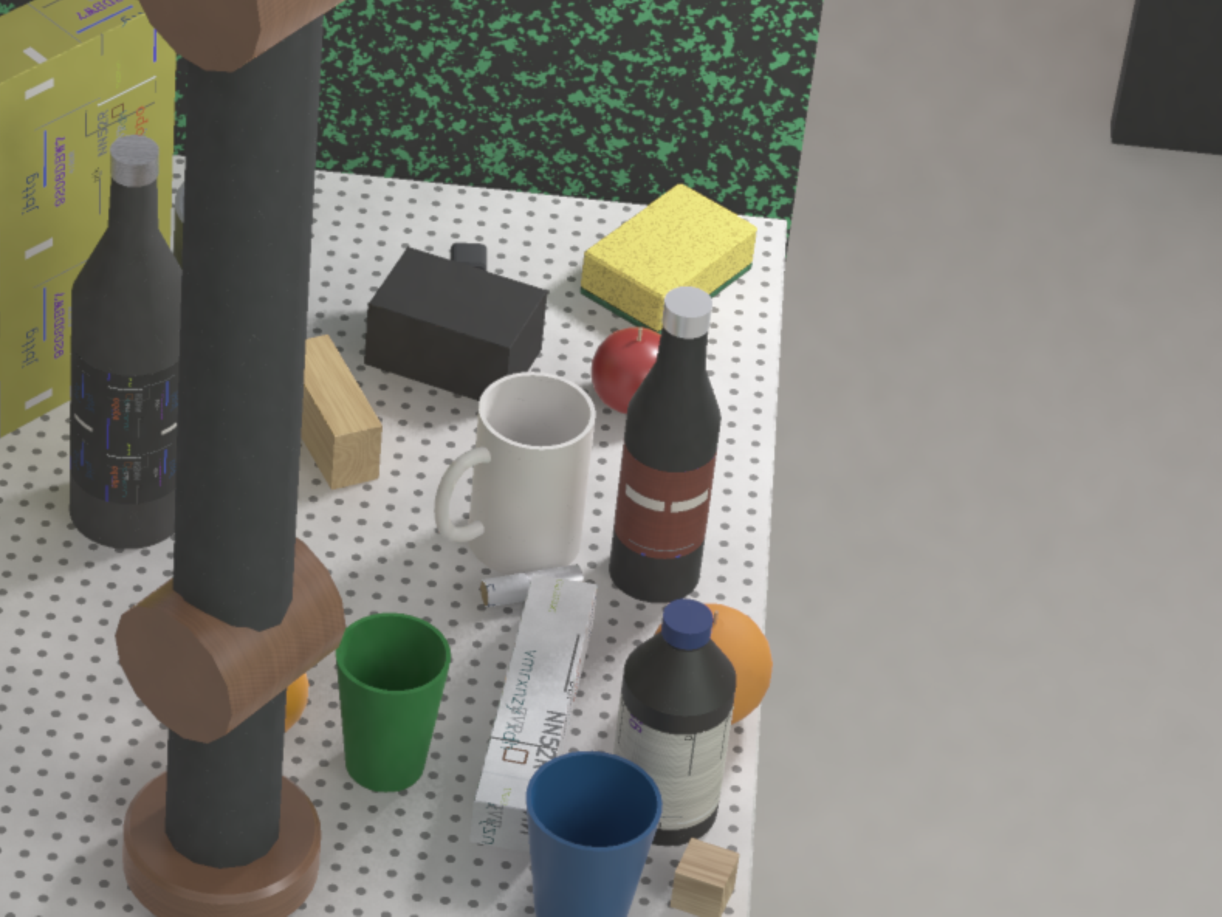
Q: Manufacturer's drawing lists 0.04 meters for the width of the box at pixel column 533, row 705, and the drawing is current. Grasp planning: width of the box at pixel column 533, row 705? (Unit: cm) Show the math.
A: True span = 4.0 cm (given)
So the width is 4.0 cm.
